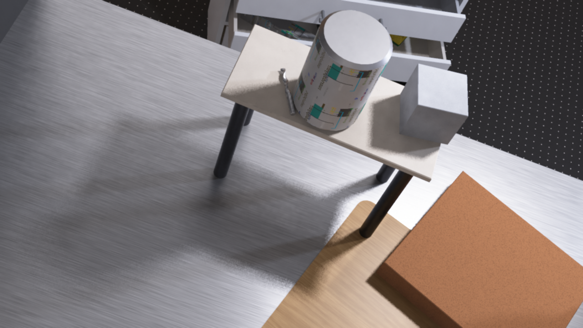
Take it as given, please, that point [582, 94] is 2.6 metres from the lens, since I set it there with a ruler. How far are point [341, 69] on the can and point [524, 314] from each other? 0.392 metres.
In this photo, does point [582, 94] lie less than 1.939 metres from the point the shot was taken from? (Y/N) N.
